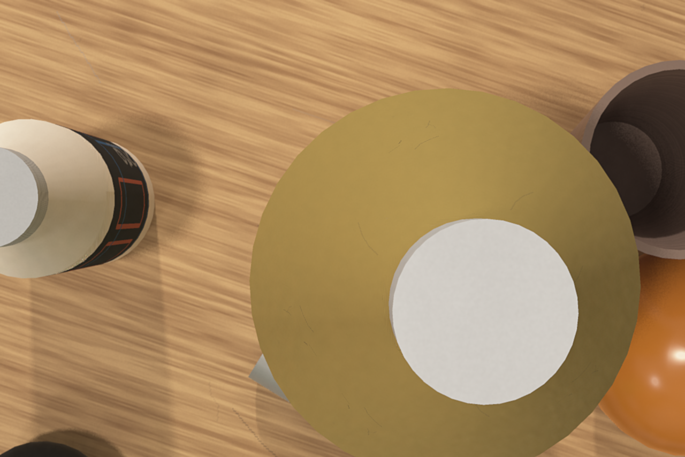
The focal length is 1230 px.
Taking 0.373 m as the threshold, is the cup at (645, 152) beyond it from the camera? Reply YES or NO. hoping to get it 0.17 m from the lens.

YES.

